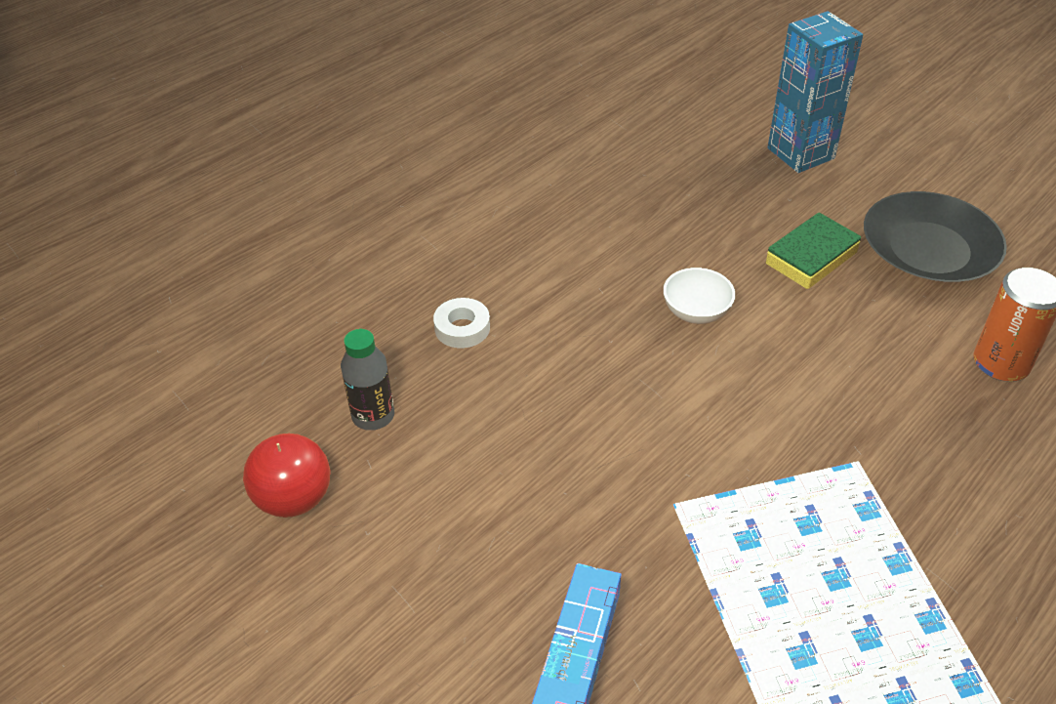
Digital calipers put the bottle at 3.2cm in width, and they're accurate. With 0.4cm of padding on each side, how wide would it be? 4cm.
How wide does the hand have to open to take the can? 4.7cm.
